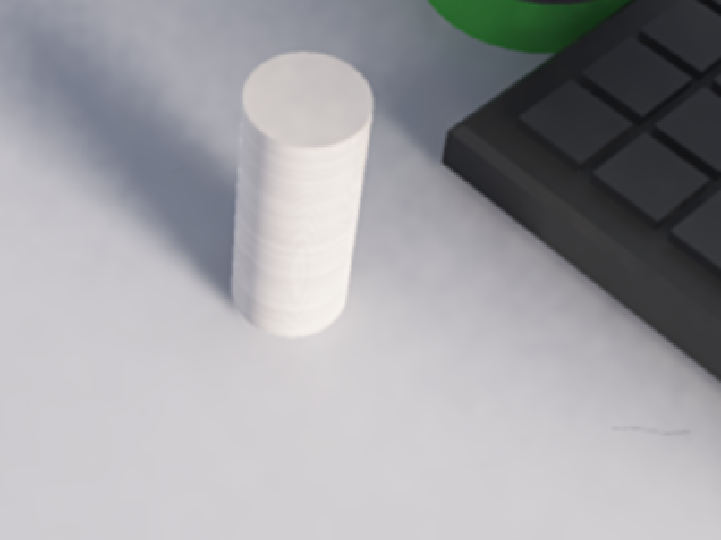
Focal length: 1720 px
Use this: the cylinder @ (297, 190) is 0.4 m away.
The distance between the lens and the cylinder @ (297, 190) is 0.4 m.
